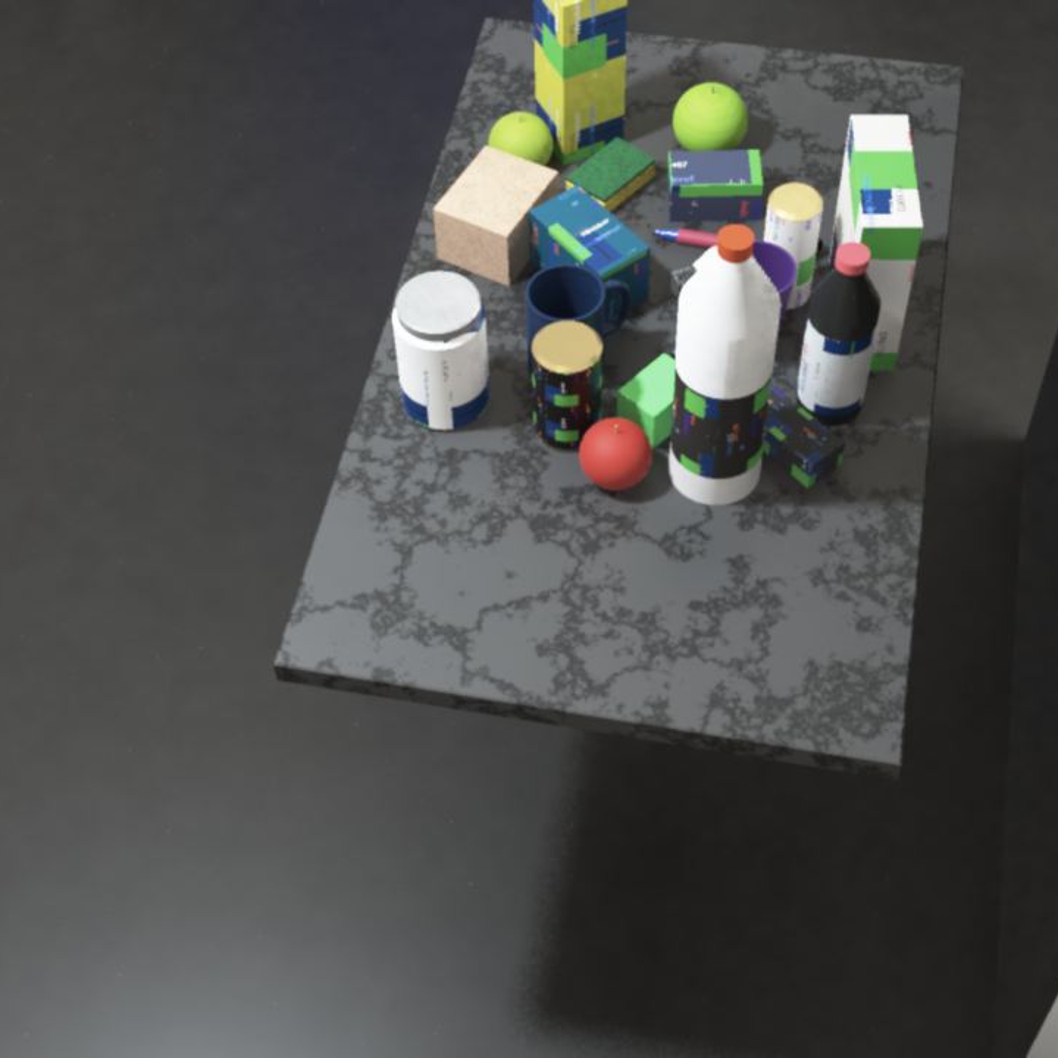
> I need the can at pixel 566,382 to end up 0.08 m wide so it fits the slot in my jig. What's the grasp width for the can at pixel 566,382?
0.06 m.
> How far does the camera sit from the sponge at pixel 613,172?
2.03 m.
